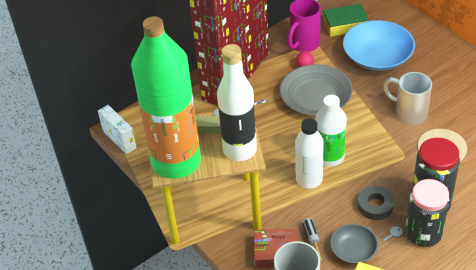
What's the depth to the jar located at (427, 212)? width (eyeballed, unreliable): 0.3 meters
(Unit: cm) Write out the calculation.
Real size ≈ 6.6 cm
Edge pixels: (408, 209), (445, 216)
Size in the image = √((445 - 408)² + (216 - 209)²) = 38 px
Focal length ≈ 850 px
Distance from the camera = focal length × real size / size in the image = 850 × 6.6 / 38 = 147.6 cm
